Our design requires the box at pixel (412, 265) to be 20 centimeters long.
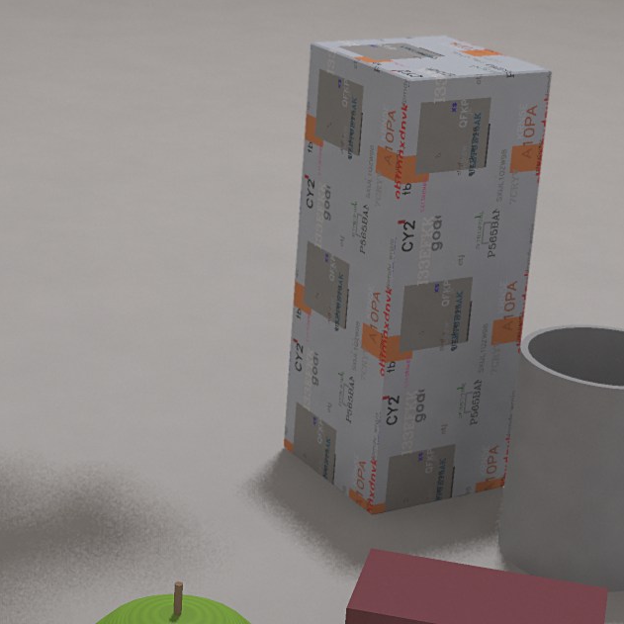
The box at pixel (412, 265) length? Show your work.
Distance from the camera ≈ 72.9 cm
Opposite edges: (400, 508), (432, 37)
Size in pixels = √((432 − 400)² + (508 − 37)²) = 472 px
Focal length ≈ 1680 px
Actual size = distance from the camera × size in pixels / focal length = 72.9 × 472 / 1680 = 20.5 cm
